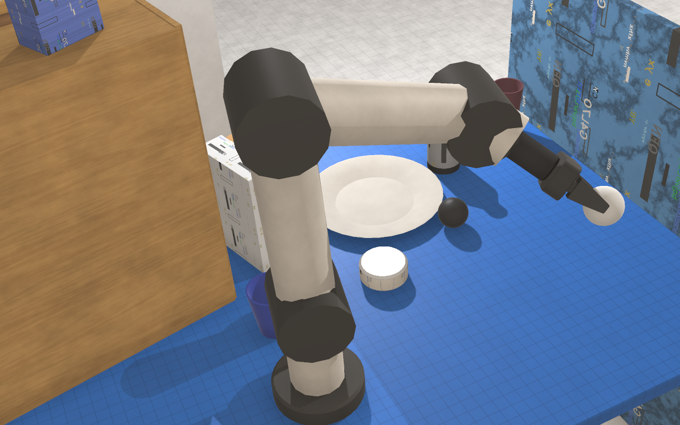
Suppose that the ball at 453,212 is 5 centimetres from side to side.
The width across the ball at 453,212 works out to 5 centimetres.
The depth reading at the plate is 148 centimetres.
